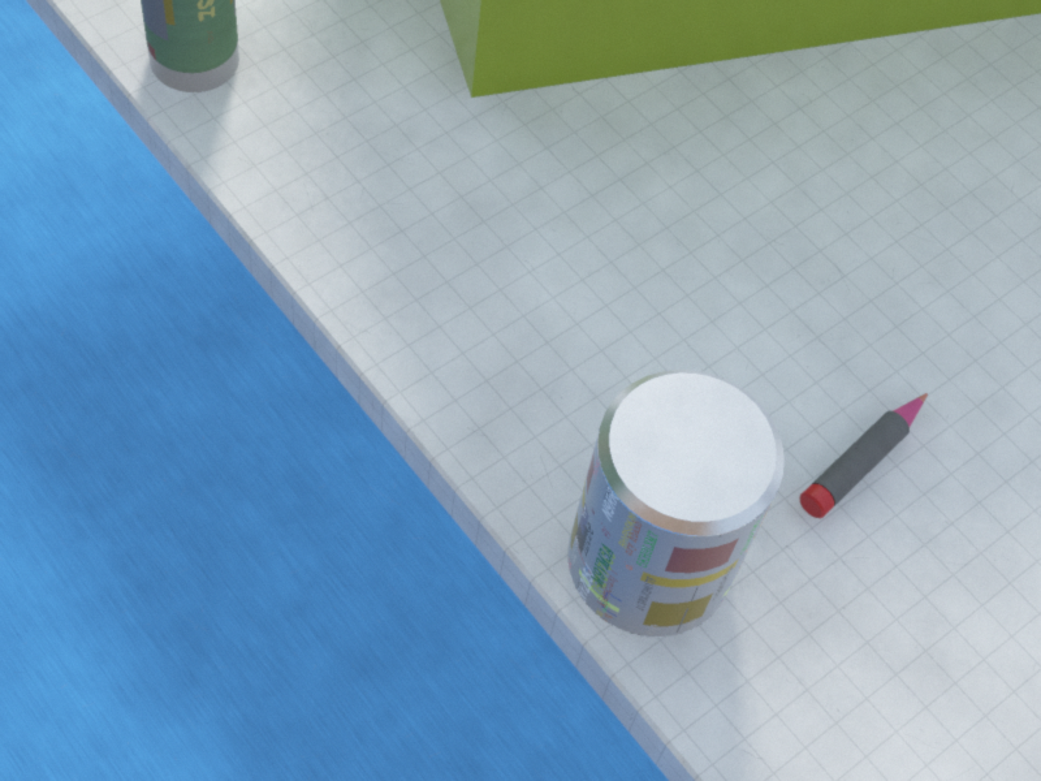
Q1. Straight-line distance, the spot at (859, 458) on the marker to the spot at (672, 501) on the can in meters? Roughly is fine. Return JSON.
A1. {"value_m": 0.16}

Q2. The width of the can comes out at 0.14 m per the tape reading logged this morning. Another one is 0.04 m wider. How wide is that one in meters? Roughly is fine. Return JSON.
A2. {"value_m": 0.18}

